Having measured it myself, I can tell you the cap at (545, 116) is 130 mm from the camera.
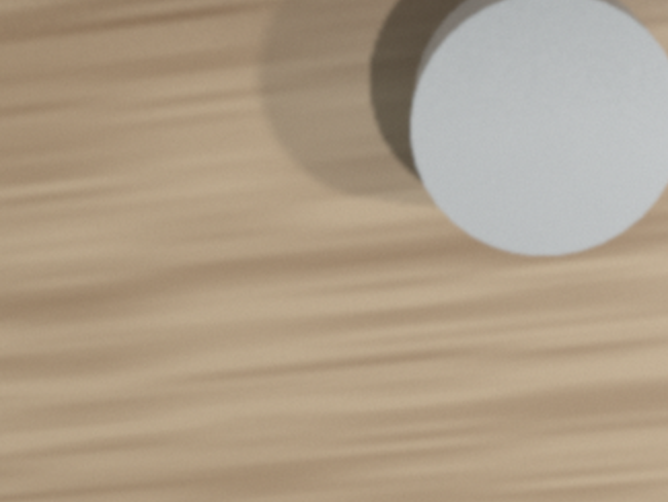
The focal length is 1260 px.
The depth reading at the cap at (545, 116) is 130 mm.
